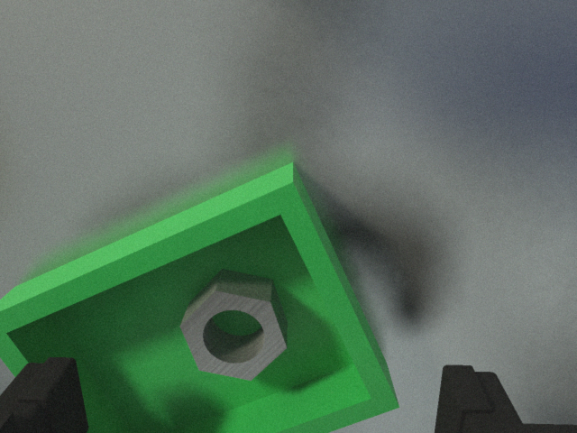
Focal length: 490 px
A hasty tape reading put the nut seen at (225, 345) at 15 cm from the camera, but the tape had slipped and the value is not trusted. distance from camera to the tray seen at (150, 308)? Around 14.6 cm
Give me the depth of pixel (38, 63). Around 12.6 cm
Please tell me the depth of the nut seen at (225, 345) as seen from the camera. Around 14.3 cm
